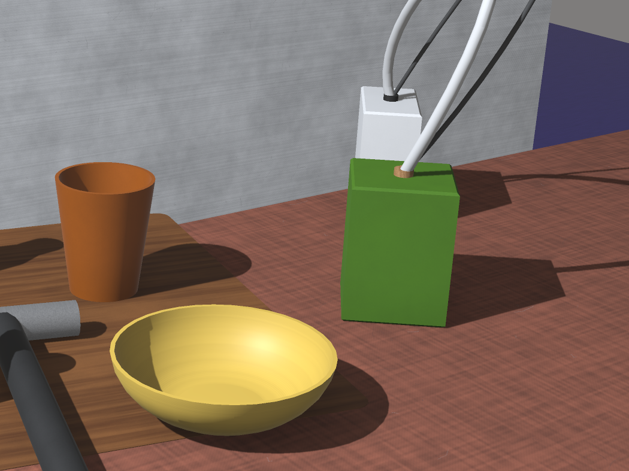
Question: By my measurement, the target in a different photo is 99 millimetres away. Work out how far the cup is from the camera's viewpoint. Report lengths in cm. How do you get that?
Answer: Actual span ≈ 6.5 cm
Endpoints: (62, 232), (146, 232)
Apparent span = 146 − 62 = 84 px
Focal length ≈ 1370 px
Depth = focal length × actual span ÷ apparent span = 1370 × 6.5 ÷ 84 = 106.0 cm
